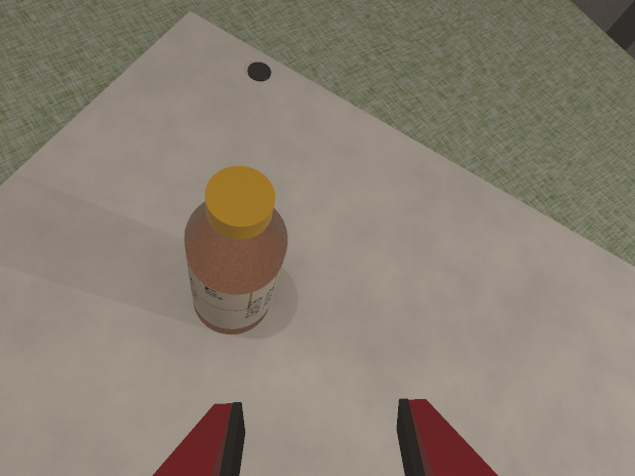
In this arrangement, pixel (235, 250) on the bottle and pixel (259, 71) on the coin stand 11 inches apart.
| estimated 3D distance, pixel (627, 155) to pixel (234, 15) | 17 inches |
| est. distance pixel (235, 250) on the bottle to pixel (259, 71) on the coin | 11 inches |
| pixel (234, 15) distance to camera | 20 inches |
